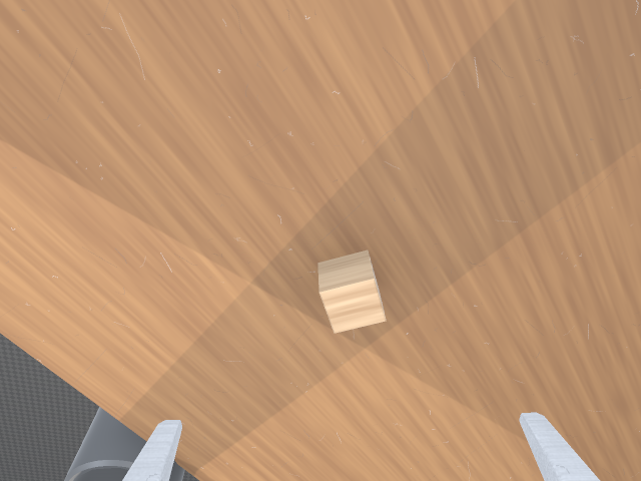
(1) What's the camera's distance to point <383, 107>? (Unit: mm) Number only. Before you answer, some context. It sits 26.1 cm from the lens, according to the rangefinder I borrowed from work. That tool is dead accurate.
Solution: 261
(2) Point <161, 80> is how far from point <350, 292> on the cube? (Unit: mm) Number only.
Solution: 166
